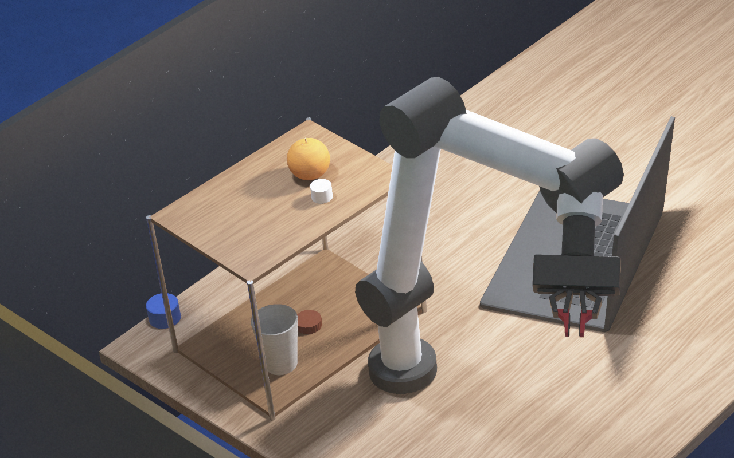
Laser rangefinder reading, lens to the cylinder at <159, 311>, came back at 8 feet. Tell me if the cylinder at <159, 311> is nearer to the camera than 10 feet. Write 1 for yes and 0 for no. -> 1
